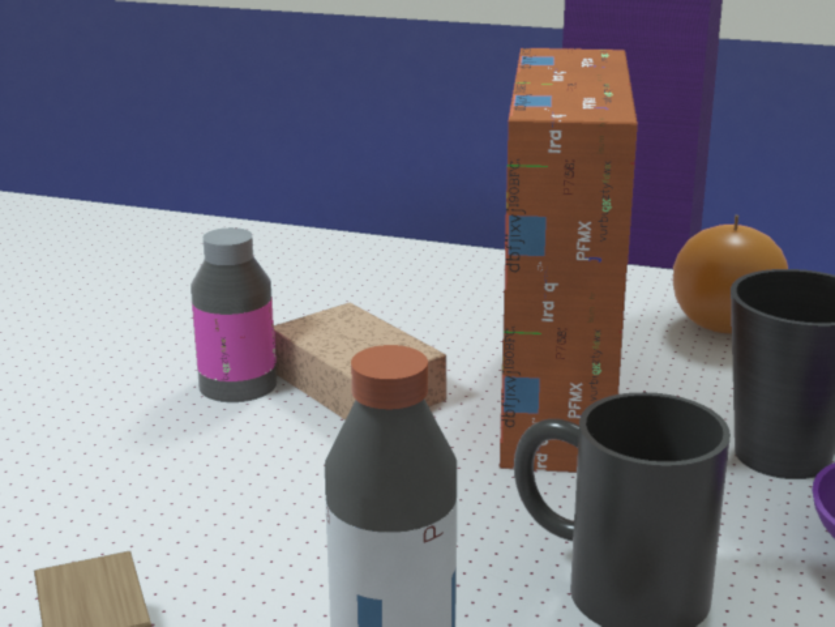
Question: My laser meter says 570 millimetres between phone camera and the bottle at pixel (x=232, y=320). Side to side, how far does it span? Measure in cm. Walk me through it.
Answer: Distance = 57.0 cm (as stated)
Edge pixels: (193, 317), (271, 312)
Size in pixels = √((271 - 193)² + (317 - 312)²) = 78 px
Focal length ≈ 1260 px
Physical size = distance × size in pixels / focal length = 57.0 × 78 / 1260 = 3.5 cm
